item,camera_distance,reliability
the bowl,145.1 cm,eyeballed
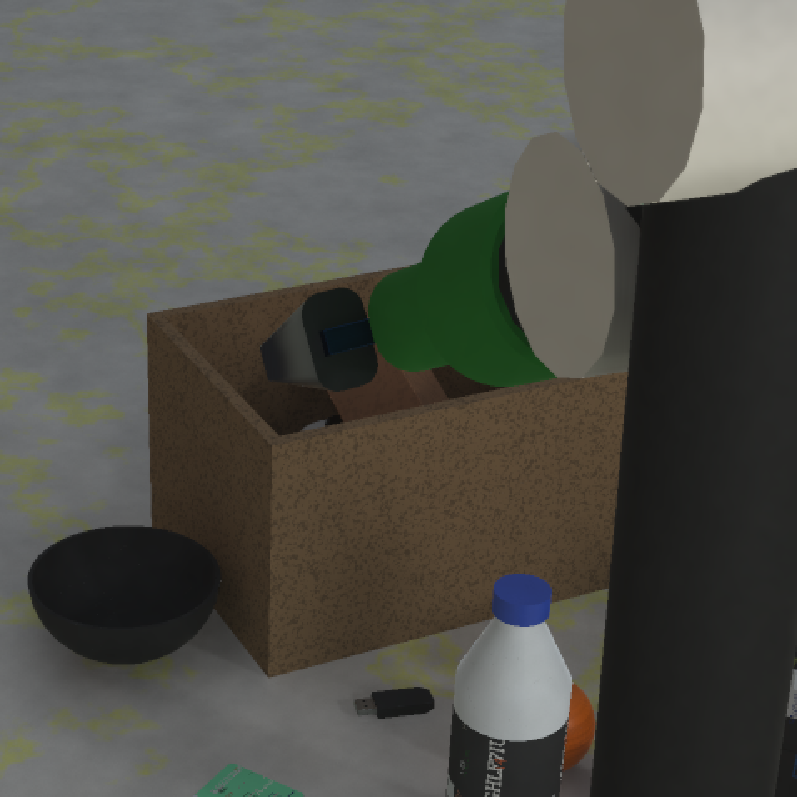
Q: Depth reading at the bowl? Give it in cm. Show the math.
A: Actual size ≈ 12.2 cm
Edge pixels: (30, 595), (217, 595)
Size in pixels = 217 - 30 = 187 px
Focal length ≈ 1920 px
Depth = focal length × actual size / size in pixels = 1920 × 12.2 / 187 = 125.3 cm
